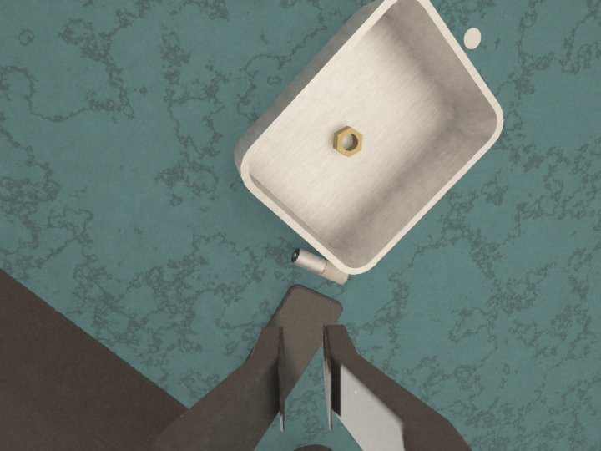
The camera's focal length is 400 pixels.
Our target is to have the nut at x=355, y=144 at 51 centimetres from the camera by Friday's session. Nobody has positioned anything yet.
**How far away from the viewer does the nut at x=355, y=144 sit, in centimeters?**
approximately 40.3 centimetres

